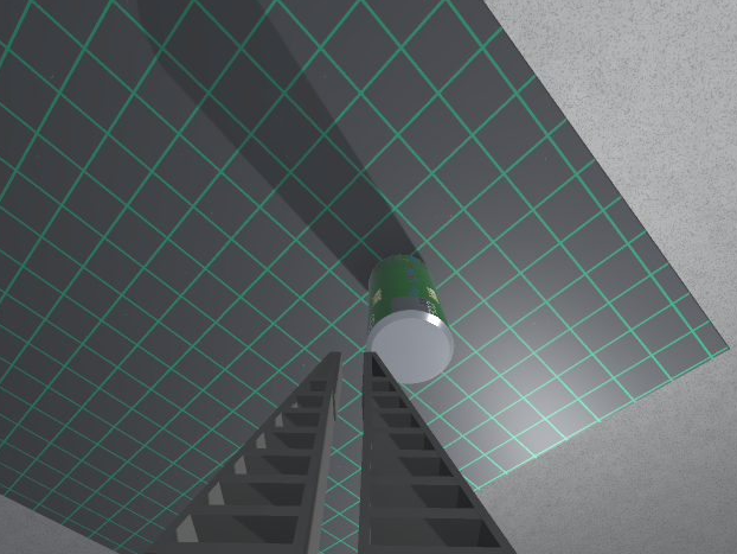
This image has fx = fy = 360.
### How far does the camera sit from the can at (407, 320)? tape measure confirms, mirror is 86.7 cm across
Approx. 25.4 cm

